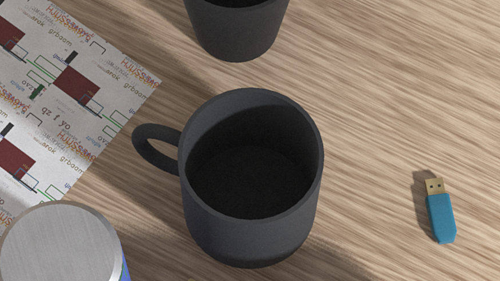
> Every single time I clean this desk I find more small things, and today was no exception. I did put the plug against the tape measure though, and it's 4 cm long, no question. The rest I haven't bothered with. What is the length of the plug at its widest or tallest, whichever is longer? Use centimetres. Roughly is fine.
4 cm.
